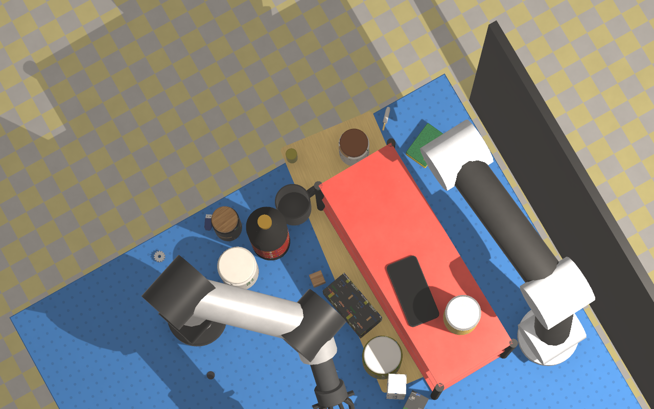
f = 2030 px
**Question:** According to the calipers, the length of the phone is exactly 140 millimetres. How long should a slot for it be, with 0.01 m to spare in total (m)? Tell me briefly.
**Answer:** Going by the figure you gave, it's 0.15 m.

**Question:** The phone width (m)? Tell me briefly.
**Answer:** 0.07 m

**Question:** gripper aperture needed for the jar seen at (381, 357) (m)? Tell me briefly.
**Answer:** 0.09 m

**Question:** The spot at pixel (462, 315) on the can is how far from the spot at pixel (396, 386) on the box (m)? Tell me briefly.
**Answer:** I get 0.28 m.

